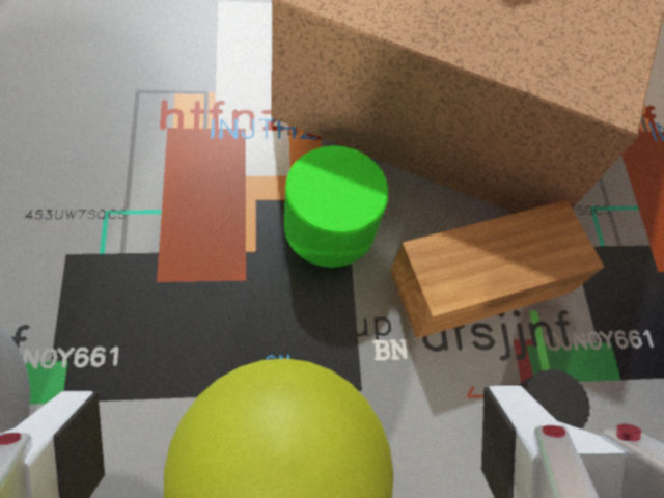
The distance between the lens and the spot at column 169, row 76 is 28 centimetres.
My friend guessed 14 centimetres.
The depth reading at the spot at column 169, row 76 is 28 centimetres.
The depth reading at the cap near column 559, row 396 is 20.1 centimetres.
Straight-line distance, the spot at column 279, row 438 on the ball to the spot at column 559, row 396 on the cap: 10.1 centimetres.
